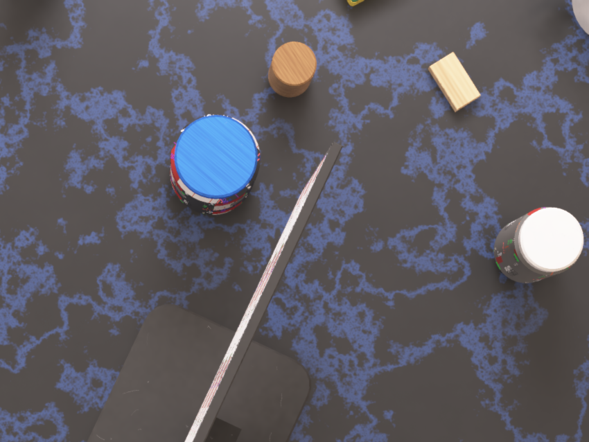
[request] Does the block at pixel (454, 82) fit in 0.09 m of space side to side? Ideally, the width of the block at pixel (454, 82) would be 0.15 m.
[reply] yes
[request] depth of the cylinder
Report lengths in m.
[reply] 1.98
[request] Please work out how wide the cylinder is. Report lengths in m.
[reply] 0.04
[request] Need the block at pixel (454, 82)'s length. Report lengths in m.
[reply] 0.05
